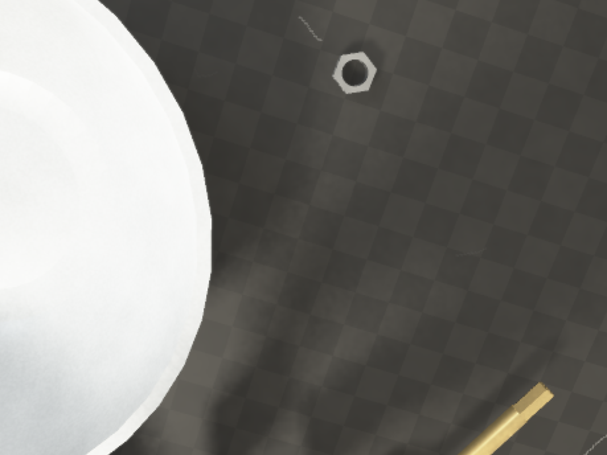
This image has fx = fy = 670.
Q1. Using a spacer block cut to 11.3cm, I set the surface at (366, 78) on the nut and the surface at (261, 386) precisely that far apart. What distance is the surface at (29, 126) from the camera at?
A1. 20.8cm

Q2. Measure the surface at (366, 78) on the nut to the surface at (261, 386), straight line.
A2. 11.3cm

